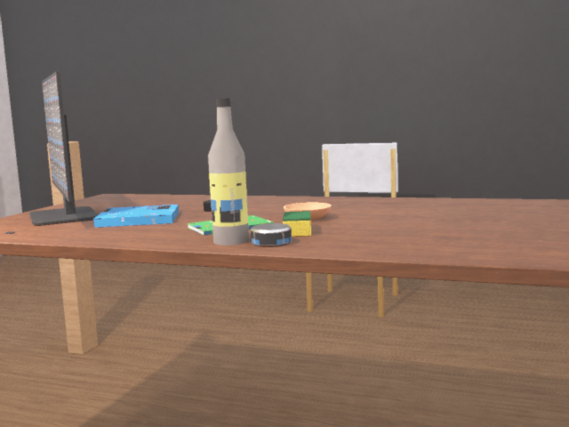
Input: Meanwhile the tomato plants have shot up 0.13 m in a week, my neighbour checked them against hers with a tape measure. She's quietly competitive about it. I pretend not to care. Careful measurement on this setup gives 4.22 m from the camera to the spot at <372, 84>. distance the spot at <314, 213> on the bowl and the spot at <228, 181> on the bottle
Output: approximately 0.31 m
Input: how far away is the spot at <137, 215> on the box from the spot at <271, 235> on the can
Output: approximately 0.48 m
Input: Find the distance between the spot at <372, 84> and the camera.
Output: 4.22 m
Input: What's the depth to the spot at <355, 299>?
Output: approximately 3.65 m
